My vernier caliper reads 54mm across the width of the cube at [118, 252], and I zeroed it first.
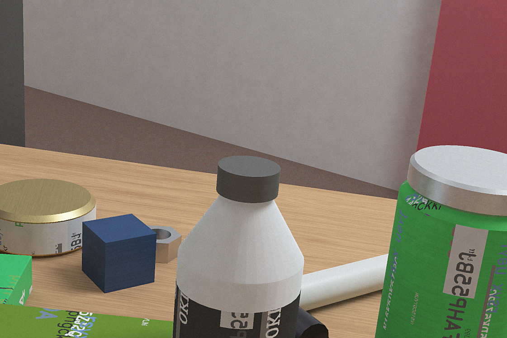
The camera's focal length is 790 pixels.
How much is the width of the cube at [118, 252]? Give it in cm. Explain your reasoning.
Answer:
Actual span ≈ 5.4 cm, as given
No estimate is needed, so the answer is 5.4 cm.
